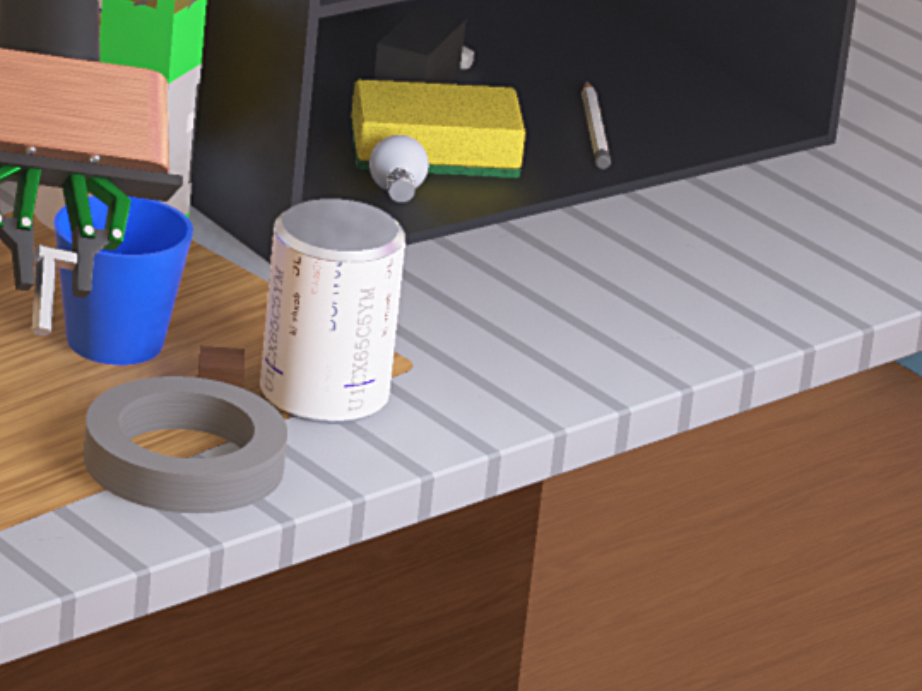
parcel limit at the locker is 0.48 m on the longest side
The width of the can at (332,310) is 0.07 m.
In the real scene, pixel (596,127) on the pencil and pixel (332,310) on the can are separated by 0.44 m, point to point.
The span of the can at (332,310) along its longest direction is 0.13 m.
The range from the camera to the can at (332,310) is 2.56 m.
